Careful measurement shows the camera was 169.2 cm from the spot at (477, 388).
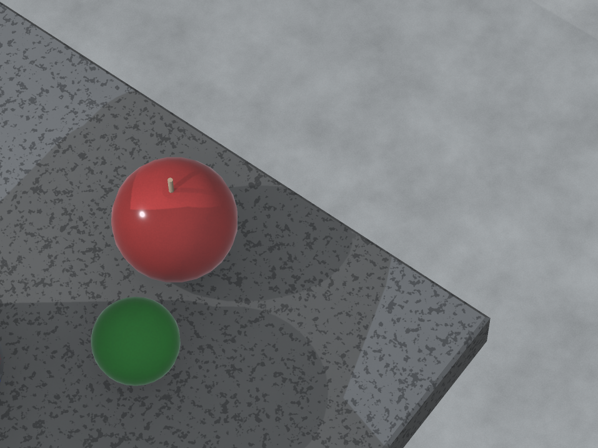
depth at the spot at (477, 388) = 169.2 cm
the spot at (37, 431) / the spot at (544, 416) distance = 77.7 cm
